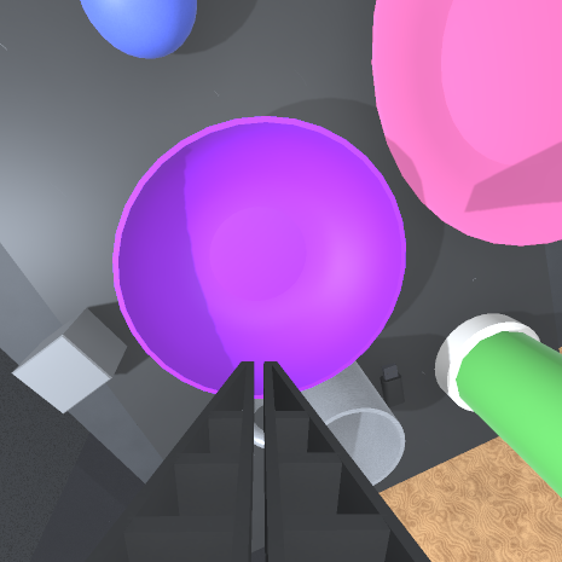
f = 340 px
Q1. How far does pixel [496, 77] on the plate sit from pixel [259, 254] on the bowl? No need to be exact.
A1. 20 cm

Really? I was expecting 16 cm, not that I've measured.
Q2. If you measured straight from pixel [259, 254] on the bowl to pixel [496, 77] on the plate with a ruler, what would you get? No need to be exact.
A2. 20 cm

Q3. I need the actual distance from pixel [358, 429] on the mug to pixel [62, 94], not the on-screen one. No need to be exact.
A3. 31 cm

